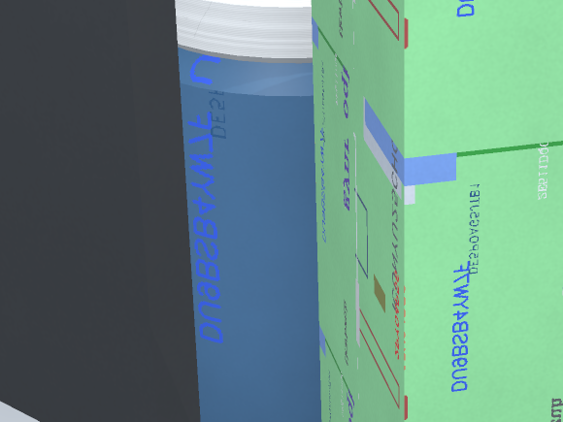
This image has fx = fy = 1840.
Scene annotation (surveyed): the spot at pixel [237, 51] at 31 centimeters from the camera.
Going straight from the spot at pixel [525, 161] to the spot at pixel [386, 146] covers 2 centimeters.
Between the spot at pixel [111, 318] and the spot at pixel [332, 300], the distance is 10 centimeters.
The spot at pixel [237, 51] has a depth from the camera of 31 centimeters.
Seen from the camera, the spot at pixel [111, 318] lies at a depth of 20 centimeters.
